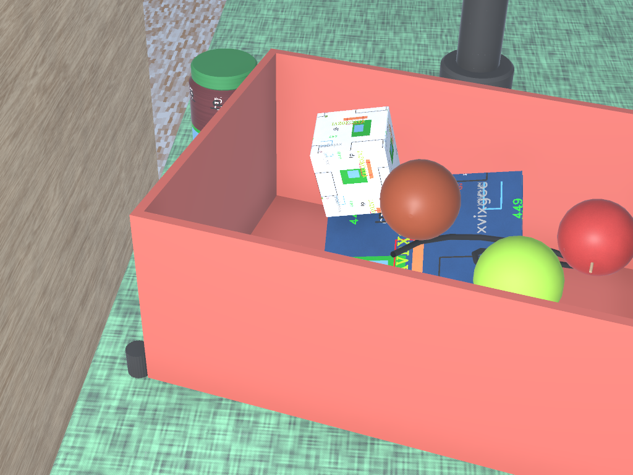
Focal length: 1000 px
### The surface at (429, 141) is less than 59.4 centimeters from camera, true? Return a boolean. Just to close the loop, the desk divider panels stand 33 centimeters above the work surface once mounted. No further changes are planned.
False.

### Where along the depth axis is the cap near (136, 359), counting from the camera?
83.9 centimeters.

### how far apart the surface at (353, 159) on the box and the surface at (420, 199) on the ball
11 centimeters.

